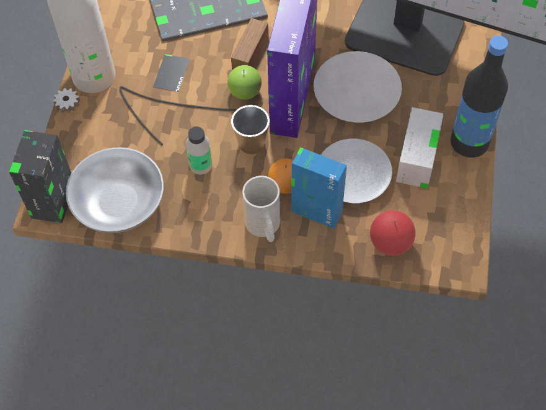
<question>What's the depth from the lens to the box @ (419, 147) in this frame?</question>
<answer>~5.9 ft</answer>
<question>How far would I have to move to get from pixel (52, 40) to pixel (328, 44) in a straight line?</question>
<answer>~4.6 ft</answer>
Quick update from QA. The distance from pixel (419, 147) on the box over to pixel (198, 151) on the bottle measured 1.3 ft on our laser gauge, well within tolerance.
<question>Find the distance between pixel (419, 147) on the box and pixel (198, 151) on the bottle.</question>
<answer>1.3 ft</answer>
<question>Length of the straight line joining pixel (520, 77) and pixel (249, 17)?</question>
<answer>~4.1 ft</answer>
